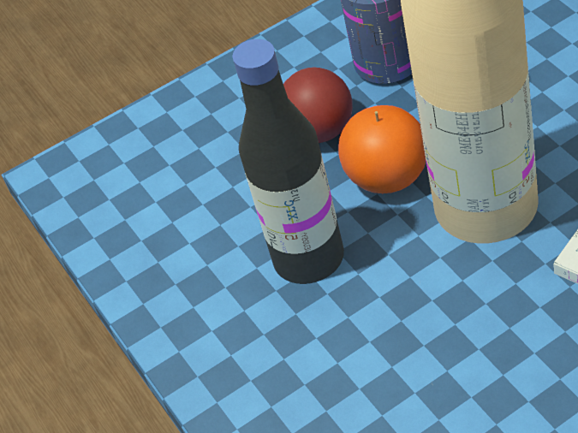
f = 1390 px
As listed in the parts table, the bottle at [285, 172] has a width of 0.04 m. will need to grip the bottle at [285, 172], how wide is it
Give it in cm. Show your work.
Real size: about 4.0 cm (as stated)
So the width is 4.0 cm.
